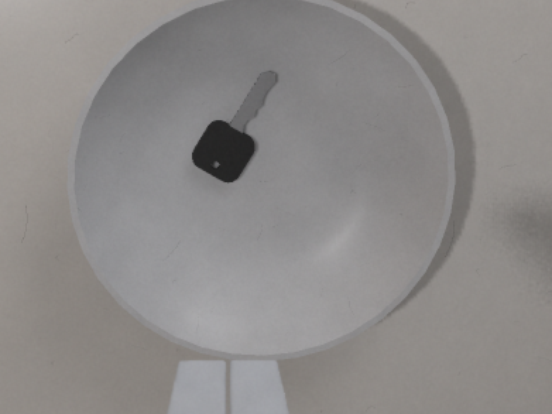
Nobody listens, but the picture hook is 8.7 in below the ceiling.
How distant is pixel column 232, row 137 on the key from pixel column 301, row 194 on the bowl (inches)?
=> About 1.7 in
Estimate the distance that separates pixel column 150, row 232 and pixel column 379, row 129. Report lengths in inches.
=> About 4.5 in
